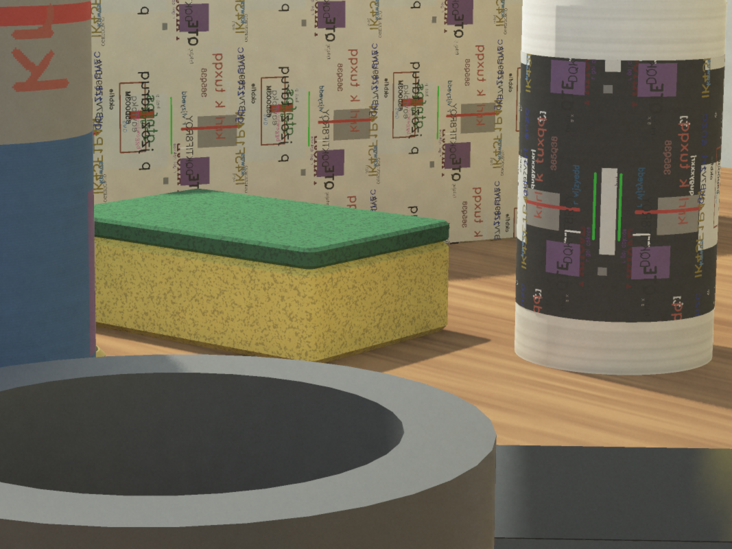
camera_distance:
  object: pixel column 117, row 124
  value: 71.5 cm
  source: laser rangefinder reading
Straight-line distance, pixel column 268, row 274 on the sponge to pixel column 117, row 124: 15.1 cm.
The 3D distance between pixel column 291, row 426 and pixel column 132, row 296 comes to 26.4 cm.
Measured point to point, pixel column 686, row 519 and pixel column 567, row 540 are 2.9 cm apart.
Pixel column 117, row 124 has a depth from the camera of 71.5 cm.
